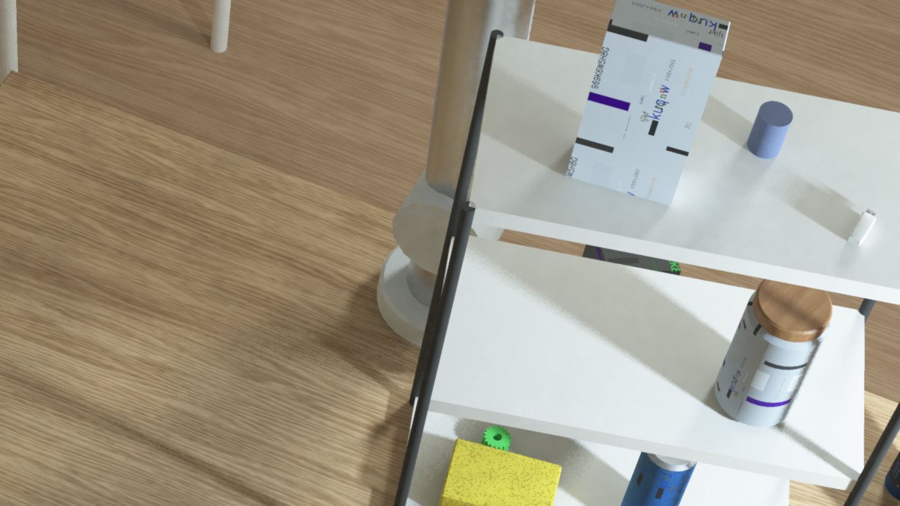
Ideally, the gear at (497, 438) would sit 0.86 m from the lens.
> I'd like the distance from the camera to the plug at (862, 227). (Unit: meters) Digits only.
1.67
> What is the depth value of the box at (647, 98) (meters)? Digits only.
1.58
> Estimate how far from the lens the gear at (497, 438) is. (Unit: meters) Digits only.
2.13
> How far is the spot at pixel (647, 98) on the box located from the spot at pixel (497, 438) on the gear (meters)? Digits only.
0.63
